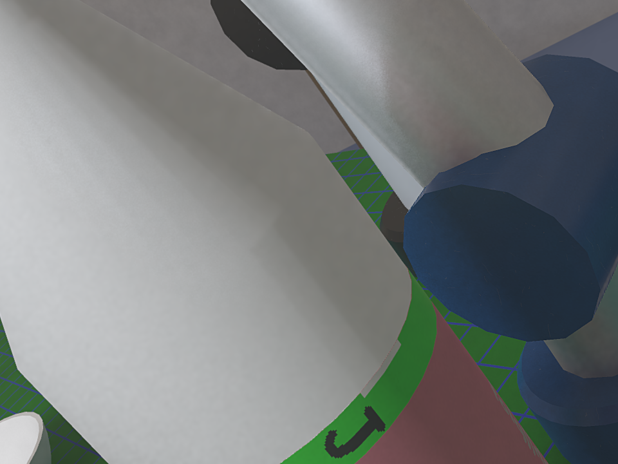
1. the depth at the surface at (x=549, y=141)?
11.4in
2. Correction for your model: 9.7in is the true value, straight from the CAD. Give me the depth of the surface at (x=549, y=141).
9.7in
